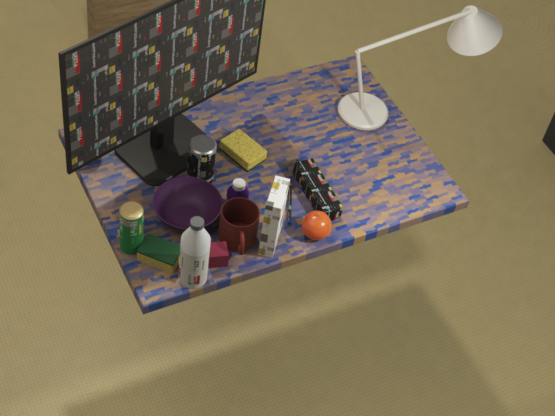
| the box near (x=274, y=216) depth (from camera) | 2.2 metres. |
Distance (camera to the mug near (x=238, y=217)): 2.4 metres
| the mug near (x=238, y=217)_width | 0.1 metres. |
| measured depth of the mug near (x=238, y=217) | 2.4 metres. |
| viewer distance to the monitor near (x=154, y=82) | 2.3 metres. |
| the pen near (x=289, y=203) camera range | 2.5 metres. |
